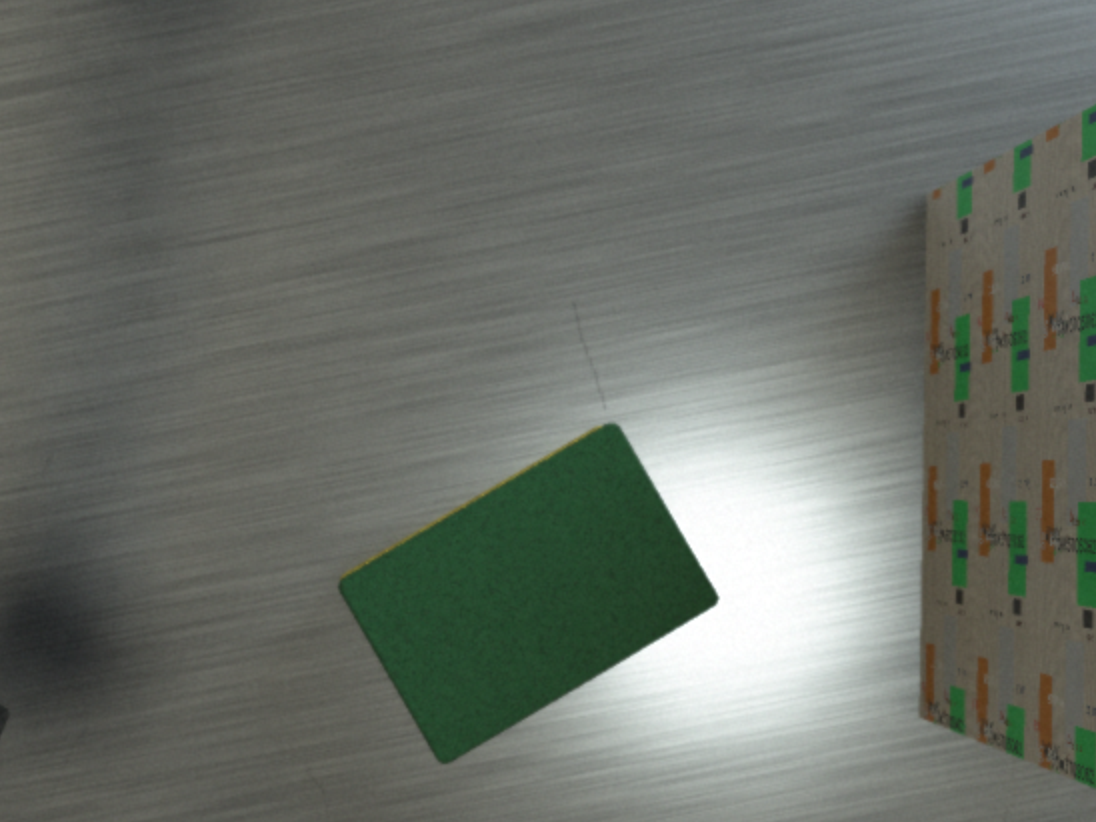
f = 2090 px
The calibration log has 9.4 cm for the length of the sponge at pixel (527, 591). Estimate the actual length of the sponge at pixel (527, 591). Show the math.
Physical span: about 9.4 cm (from the question)
Answer: 9.4 cm
